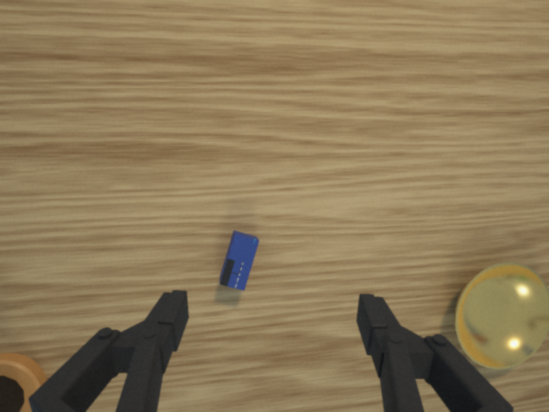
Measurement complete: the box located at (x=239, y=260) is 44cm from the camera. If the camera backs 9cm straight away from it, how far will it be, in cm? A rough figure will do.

53cm

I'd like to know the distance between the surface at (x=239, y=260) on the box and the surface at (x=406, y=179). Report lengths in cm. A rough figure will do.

26cm

